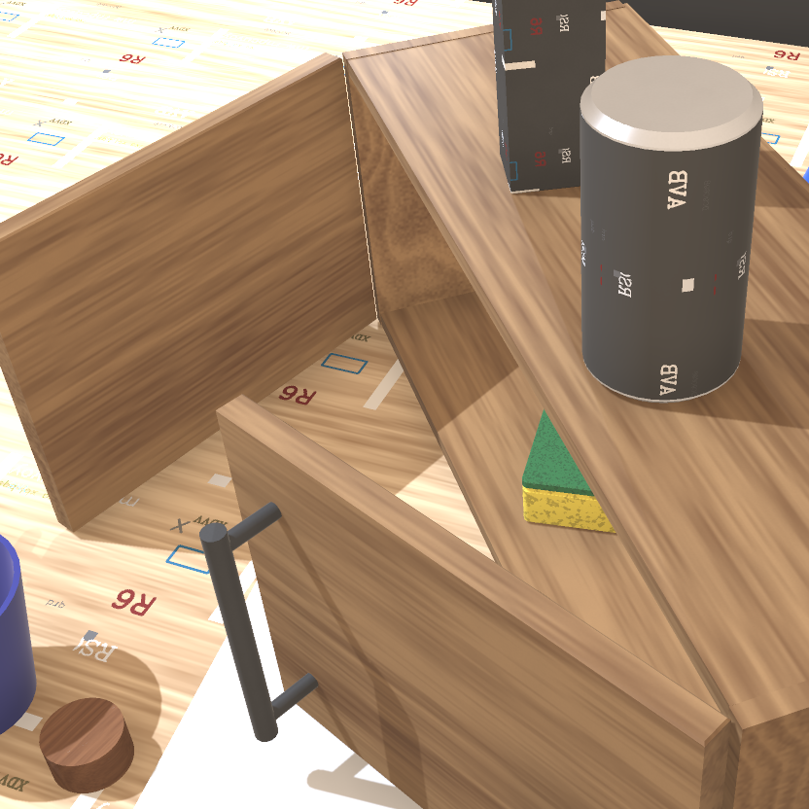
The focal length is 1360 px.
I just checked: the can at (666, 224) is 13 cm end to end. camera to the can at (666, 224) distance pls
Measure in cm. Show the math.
Physical size ≈ 13.0 cm (given)
Opposite edges: (671, 55), (671, 402)
Size in the image = 402 − 55 = 347 px
Distance = focal length × physical size / size in the image = 1360 × 13.0 / 347 = 51.0 cm
